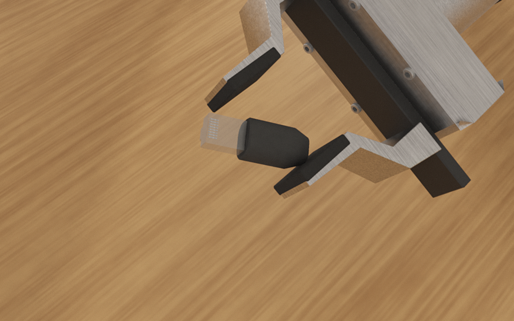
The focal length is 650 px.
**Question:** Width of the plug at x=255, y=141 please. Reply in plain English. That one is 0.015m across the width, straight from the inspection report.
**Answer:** 0.015m wide.

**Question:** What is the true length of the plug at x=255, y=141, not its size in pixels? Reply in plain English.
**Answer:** It's 0.039m long.

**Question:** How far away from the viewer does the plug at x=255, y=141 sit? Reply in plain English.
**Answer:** The camera is 0.222m from the plug at x=255, y=141.

